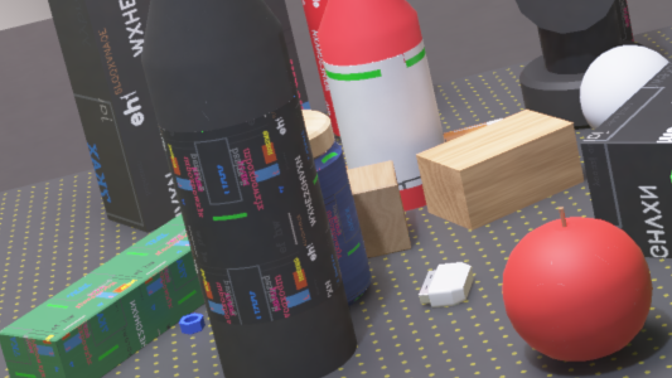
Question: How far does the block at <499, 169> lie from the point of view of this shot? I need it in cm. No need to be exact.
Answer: Its depth is about 111 cm.

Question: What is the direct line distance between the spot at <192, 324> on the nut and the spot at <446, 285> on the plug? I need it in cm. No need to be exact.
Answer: They're about 15 cm apart.

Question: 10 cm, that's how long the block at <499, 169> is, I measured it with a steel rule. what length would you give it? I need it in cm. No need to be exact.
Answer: The answer is 10 cm.

